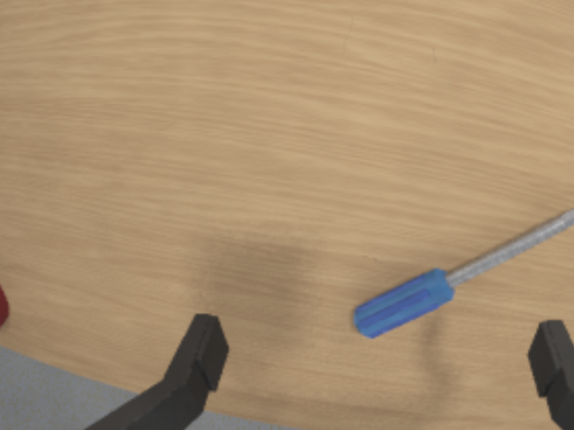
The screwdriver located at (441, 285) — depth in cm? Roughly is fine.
20 cm.

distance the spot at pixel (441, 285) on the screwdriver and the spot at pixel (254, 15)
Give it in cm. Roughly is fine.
16 cm.

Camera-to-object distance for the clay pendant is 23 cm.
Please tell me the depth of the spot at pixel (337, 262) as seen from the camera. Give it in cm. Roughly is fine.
23 cm.

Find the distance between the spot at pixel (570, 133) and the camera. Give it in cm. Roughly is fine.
16 cm.

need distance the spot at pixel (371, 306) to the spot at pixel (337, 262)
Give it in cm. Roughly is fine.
3 cm.

